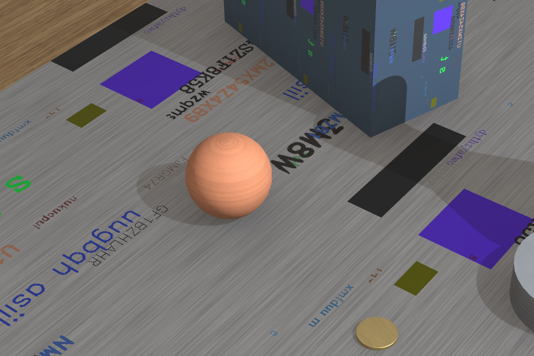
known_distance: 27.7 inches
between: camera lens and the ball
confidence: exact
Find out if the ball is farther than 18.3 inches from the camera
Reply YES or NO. YES
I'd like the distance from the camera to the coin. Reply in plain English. The depth is 26 inches.
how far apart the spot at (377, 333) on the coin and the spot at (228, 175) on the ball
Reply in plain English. Straight line: 5.2 inches.
